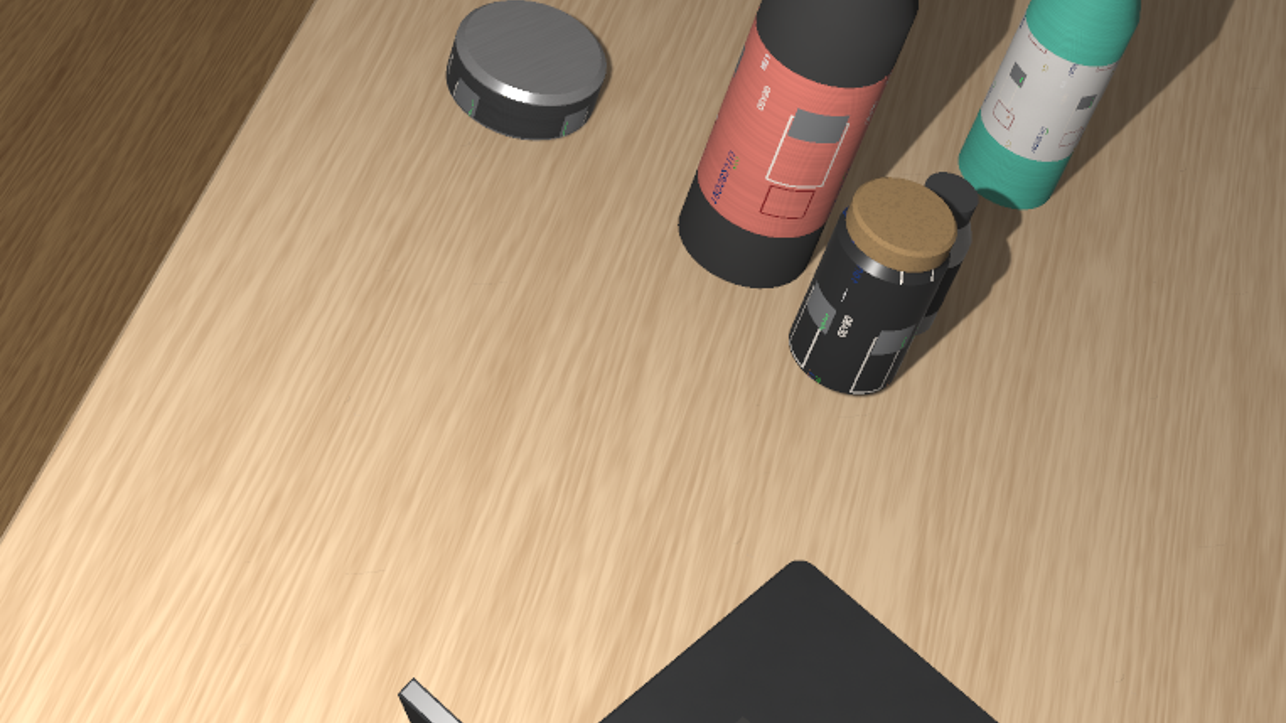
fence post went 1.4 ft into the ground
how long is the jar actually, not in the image 0.4 ft
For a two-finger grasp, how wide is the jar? 0.2 ft
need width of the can 0.3 ft
